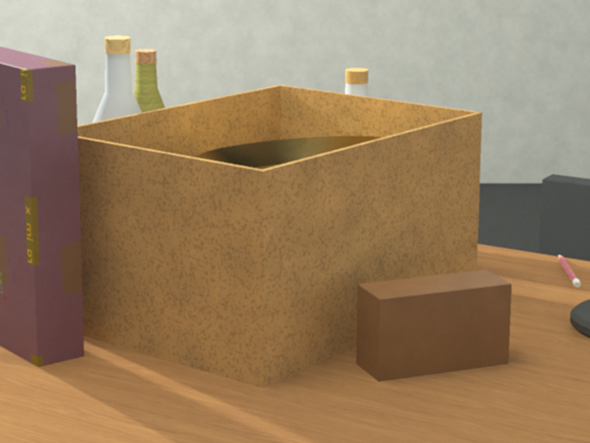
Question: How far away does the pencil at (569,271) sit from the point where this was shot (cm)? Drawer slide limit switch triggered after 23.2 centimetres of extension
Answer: 187 centimeters.

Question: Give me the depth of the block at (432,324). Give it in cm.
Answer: 153 centimeters.

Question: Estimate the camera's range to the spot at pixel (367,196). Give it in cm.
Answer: 159 centimeters.

